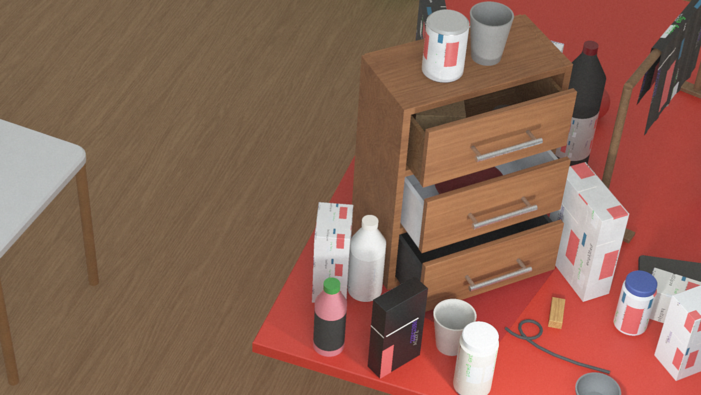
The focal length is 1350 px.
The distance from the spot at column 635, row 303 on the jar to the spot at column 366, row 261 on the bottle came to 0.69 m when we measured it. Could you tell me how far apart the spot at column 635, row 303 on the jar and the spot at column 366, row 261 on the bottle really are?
Straight line: 0.69 m.
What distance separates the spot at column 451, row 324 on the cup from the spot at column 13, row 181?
I get 1.73 m.
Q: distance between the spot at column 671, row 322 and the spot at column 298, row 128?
Straight line: 2.63 m.
